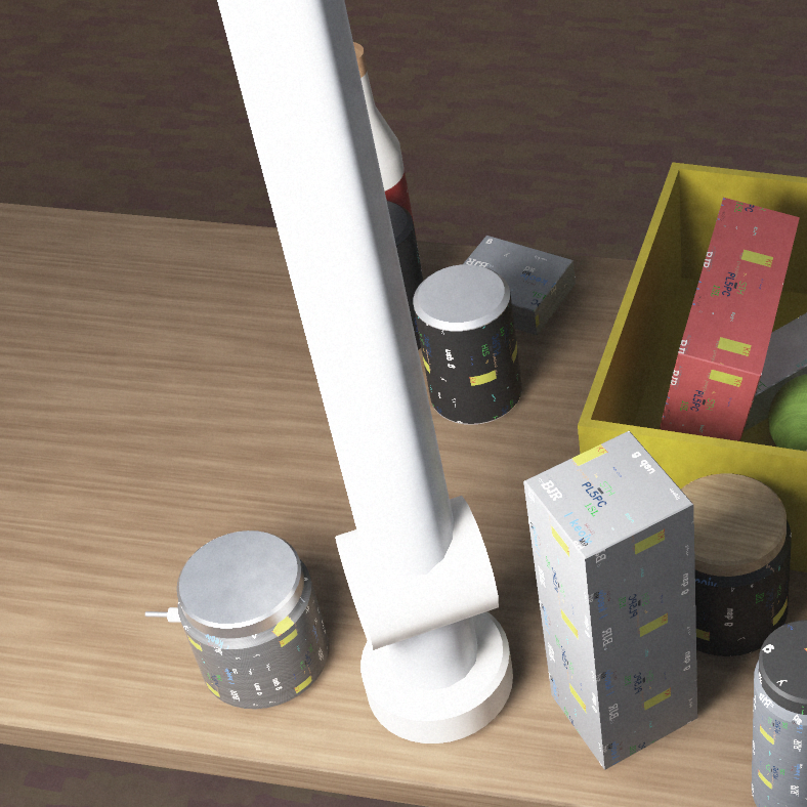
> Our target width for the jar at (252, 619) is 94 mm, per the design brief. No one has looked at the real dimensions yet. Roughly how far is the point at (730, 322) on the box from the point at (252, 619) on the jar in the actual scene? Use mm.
about 390 mm
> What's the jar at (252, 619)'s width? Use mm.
about 86 mm
